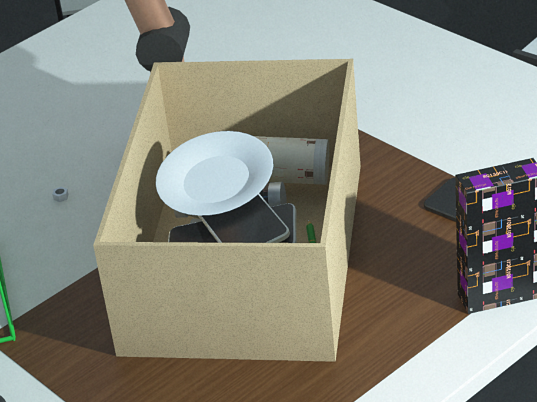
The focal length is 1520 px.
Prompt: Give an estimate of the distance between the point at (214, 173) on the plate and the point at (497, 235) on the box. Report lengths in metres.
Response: 0.36 meters

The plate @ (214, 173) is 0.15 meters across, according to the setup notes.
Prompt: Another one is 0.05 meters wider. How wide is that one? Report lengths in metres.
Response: 0.2 meters

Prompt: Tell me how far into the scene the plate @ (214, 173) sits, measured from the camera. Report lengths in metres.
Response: 1.93 meters

